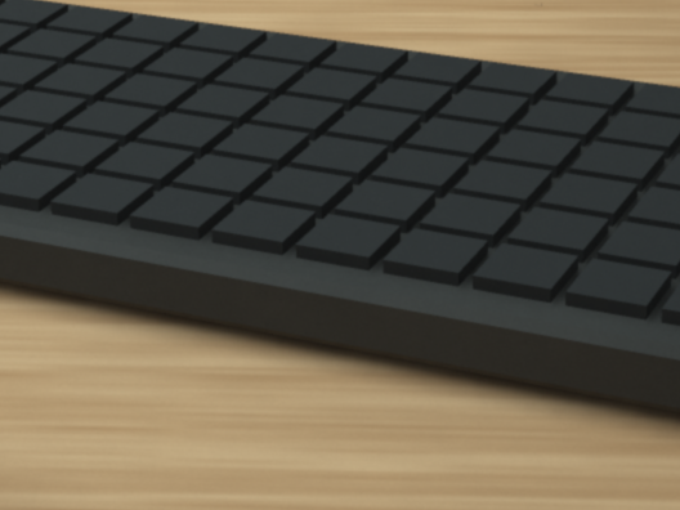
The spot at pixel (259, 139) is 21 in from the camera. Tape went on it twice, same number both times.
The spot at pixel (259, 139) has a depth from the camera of 21 in.
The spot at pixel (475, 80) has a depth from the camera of 22.2 in.
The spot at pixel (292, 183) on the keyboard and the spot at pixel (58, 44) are 4.2 in apart.
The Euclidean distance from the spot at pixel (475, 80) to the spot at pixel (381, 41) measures 3.4 in.
